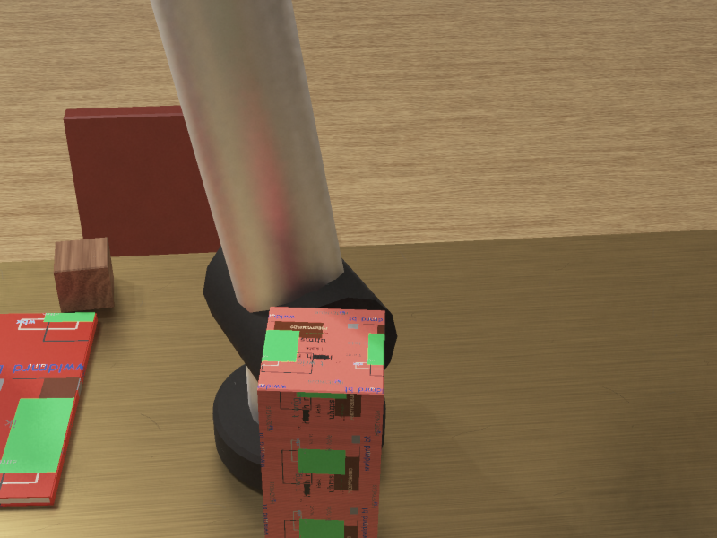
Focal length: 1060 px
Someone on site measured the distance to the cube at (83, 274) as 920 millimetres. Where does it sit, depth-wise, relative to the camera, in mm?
The answer is 920 millimetres.
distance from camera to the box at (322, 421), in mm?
589 millimetres from the camera.
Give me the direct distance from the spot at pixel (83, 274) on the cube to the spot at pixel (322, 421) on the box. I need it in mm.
I get 405 millimetres.
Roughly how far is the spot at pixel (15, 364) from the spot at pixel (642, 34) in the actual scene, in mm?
I get 3086 millimetres.
